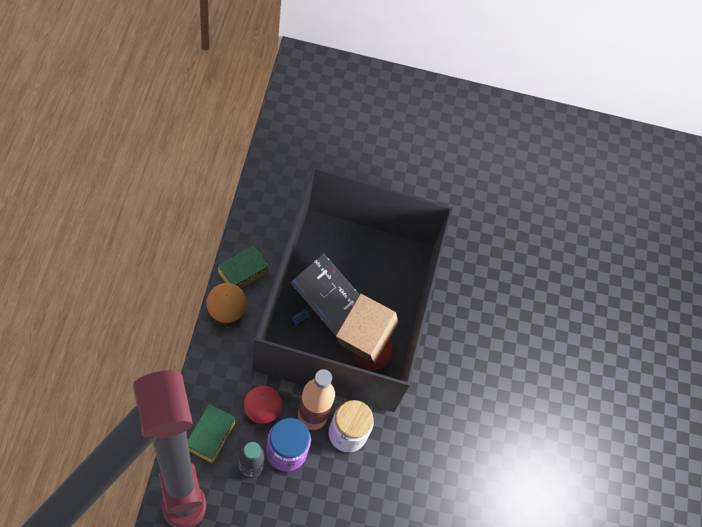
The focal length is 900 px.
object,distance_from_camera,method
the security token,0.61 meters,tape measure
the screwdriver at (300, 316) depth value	1.86 meters
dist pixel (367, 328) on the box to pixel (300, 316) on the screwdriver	0.2 meters
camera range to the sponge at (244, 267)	1.89 meters
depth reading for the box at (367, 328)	1.71 meters
